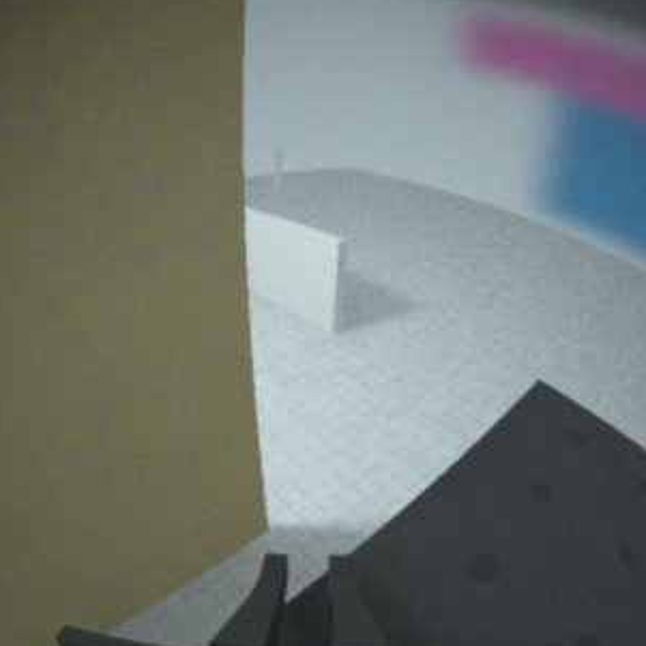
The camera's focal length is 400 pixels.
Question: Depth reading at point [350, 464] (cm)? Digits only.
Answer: 95.5

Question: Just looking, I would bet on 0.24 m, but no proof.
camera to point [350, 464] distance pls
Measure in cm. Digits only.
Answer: 95.5

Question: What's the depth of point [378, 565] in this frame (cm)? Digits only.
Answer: 12.4

